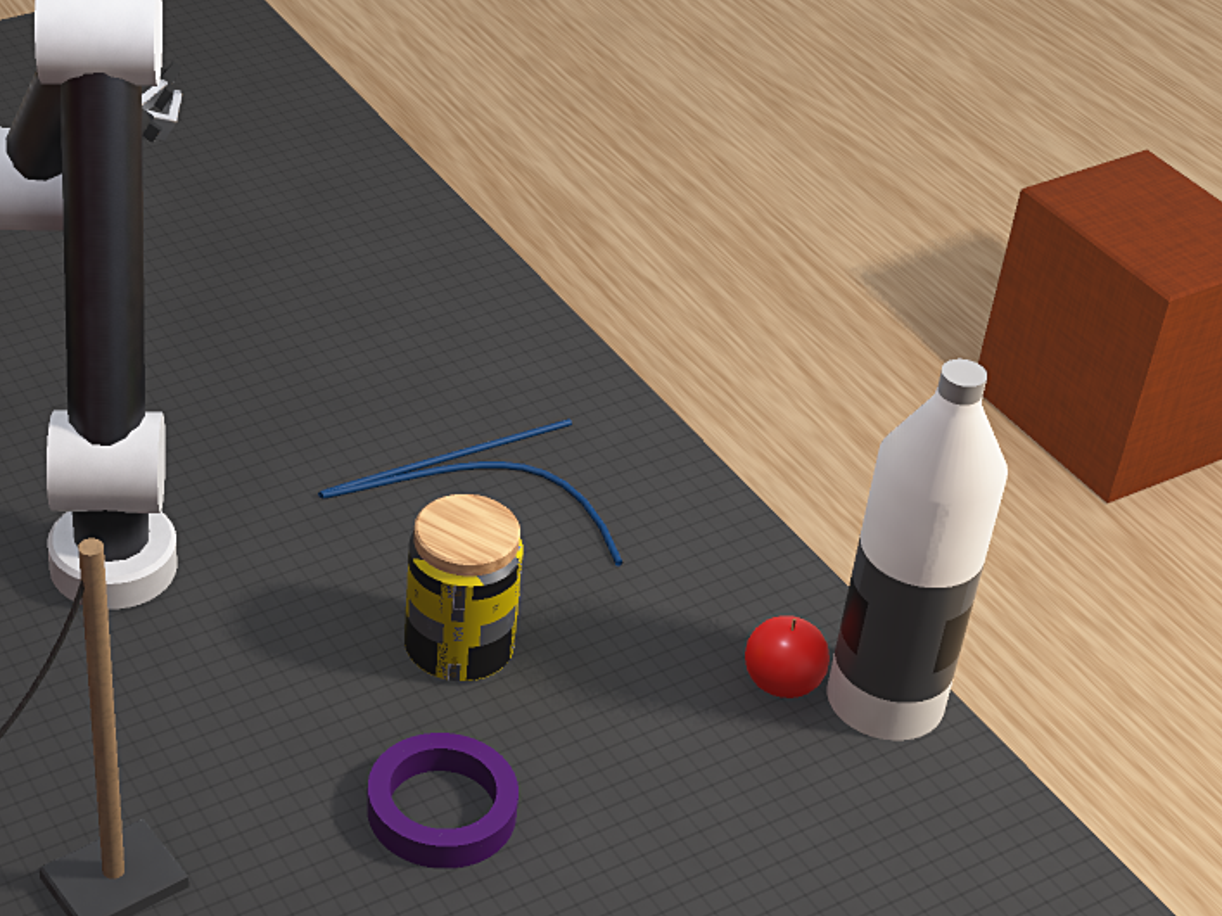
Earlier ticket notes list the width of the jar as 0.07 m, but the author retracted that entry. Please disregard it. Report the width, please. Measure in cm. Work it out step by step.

Depth ≈ 171.0 cm
Endpoints: (406, 584), (519, 590)
Size in the image = √((519 - 406)² + (590 - 584)²) = 113 px
Focal length ≈ 2330 px
Real size = depth · size in the image / focal length = 171.0 · 113 / 2330 = 8.3 cm
